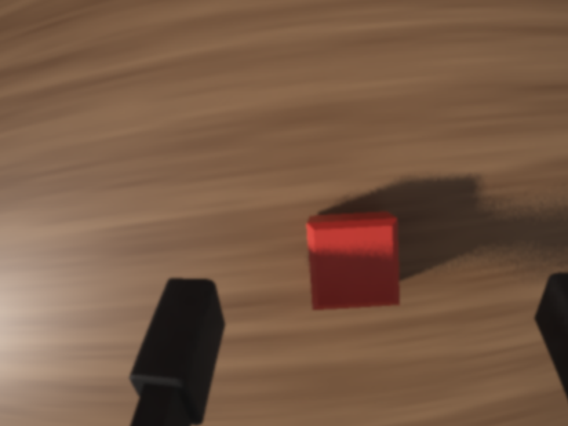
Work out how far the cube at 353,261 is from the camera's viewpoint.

4 inches

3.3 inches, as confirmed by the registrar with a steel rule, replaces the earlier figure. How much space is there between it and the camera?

3.3 inches

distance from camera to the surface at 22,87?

4.1 inches

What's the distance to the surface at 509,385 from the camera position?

3.9 inches

